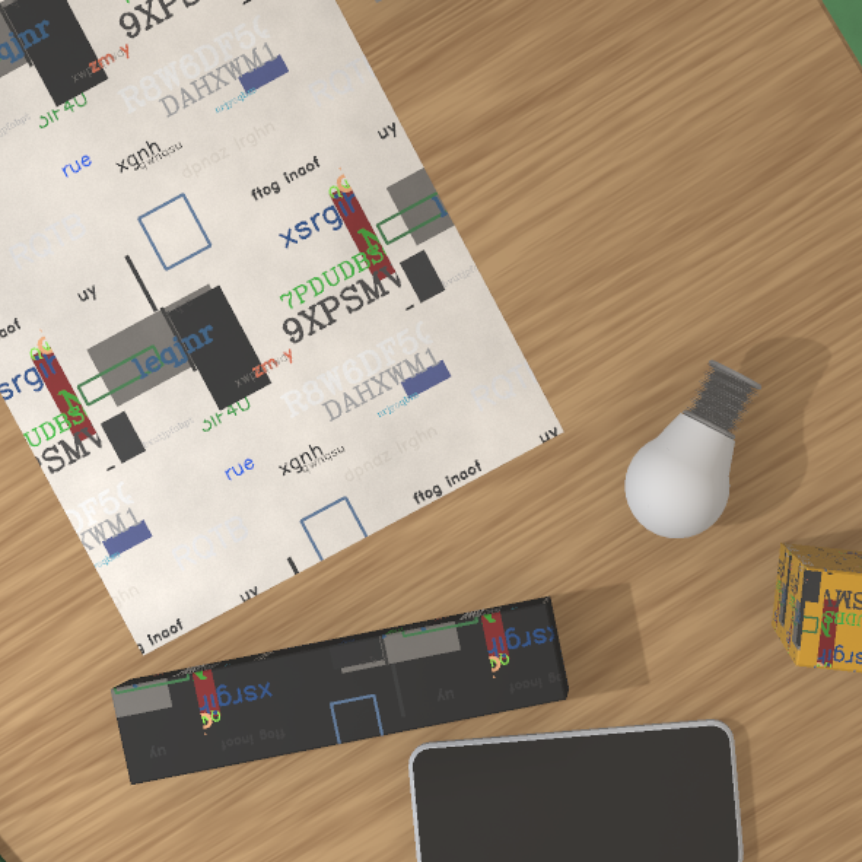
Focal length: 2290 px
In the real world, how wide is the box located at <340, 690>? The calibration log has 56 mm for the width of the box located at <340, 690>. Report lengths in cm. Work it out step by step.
Actual span = 5.6 cm, as given
So the width is 5.6 cm.
